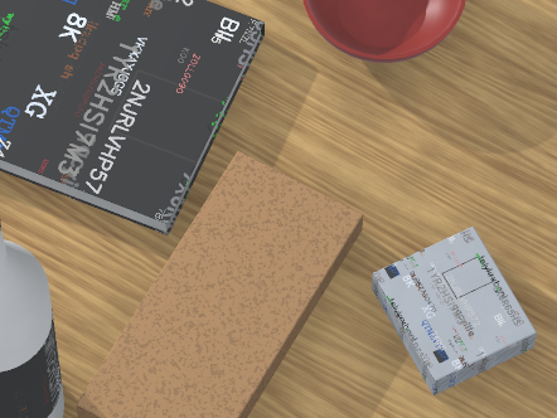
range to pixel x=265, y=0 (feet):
7.6
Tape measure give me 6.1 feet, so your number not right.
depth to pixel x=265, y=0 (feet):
6.1
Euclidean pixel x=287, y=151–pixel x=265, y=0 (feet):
0.3
